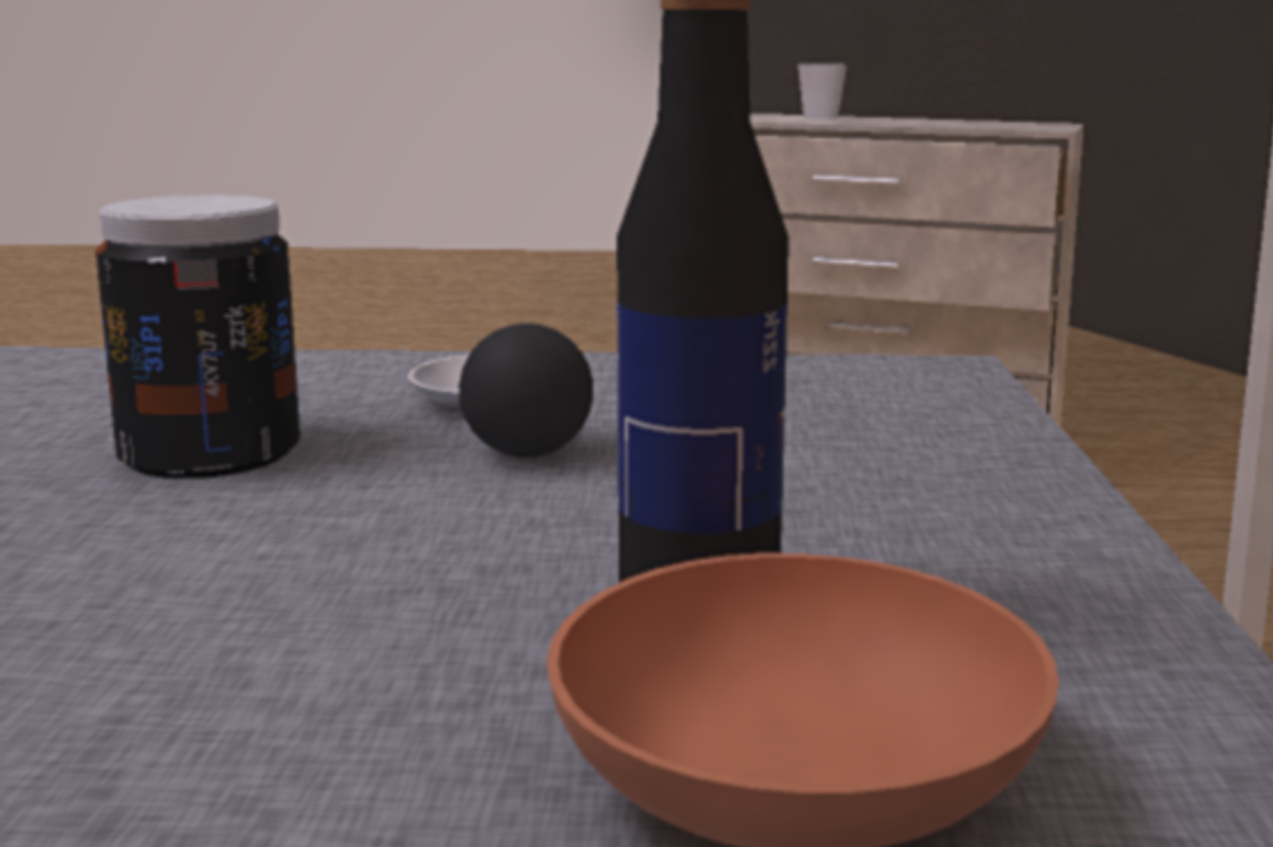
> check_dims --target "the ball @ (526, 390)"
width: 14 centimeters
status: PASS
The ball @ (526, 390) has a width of 14 centimeters.
